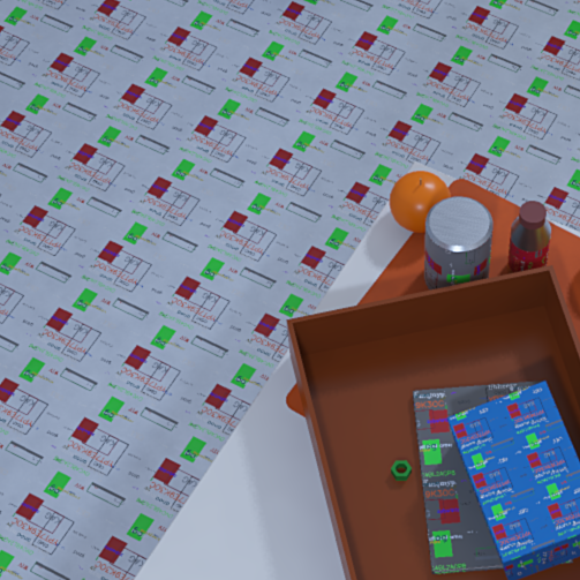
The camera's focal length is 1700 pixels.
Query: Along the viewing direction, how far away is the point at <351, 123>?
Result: 10.6 ft
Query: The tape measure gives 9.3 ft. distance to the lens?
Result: 9.3 ft
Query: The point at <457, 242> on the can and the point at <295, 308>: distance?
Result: 3.4 ft
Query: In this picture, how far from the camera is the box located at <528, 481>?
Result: 4.9 ft
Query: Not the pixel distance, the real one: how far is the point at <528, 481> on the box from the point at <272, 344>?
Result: 3.7 ft
